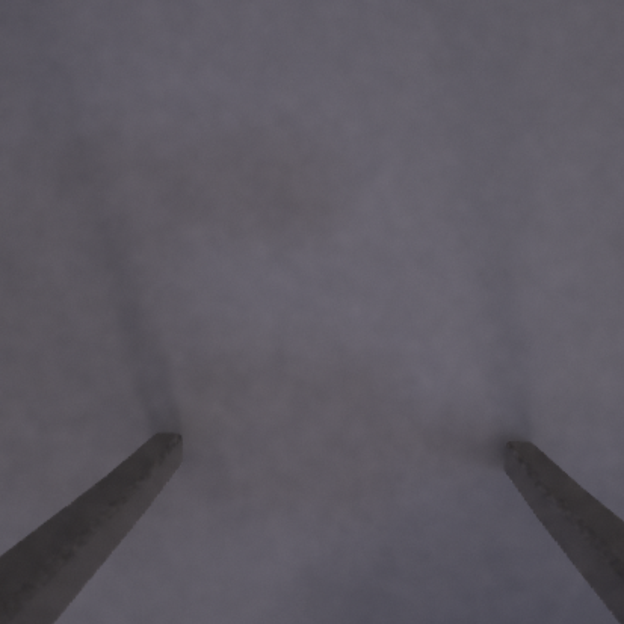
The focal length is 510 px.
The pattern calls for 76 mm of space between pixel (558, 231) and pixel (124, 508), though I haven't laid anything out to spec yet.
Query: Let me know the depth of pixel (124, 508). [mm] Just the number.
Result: 113
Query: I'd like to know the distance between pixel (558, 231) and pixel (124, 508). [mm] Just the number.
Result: 126
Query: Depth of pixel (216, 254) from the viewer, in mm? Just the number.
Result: 142
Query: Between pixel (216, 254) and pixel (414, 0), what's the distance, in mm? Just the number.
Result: 85
